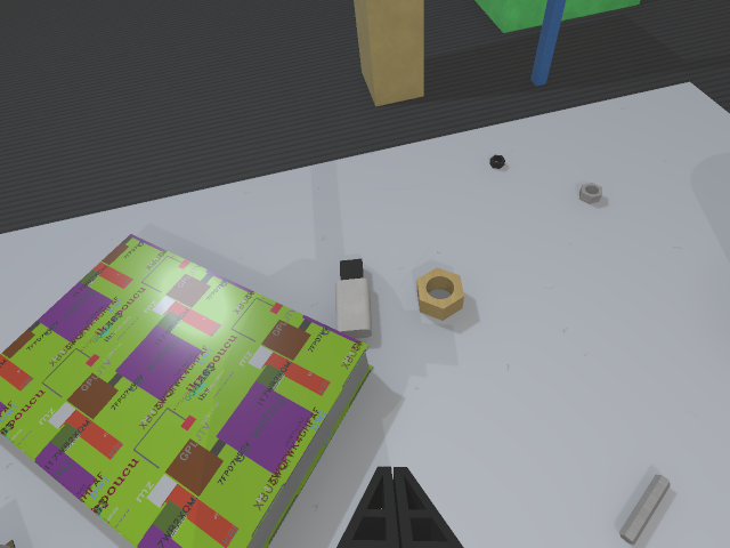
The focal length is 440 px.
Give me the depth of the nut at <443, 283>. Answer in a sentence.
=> Along the camera's viewing axis, the nut at <443, 283> is 27 centimeters out.
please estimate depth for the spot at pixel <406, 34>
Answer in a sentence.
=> Relative to the camera, the spot at pixel <406, 34> sits at a depth of 134.3 centimeters.
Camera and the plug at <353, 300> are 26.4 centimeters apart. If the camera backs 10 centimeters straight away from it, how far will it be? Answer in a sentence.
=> That comes to 36.4 centimeters.
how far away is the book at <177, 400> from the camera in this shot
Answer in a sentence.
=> The camera is separated from the book at <177, 400> by 22.1 centimeters.
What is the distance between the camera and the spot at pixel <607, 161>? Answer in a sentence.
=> Measured from the camera, the spot at pixel <607, 161> is 32.7 centimeters away.
